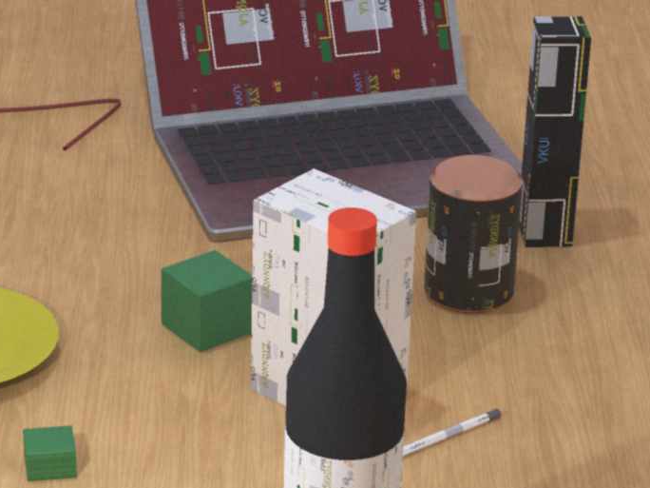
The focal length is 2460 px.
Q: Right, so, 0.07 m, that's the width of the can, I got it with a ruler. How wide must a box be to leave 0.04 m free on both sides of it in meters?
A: 0.15 m
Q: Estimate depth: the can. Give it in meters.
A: 1.87 m
